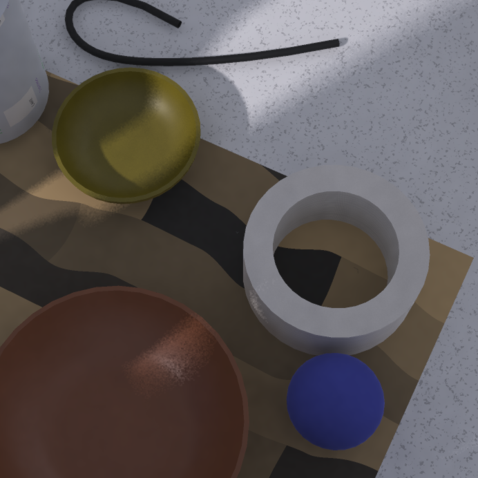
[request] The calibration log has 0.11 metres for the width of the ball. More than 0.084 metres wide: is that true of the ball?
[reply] yes
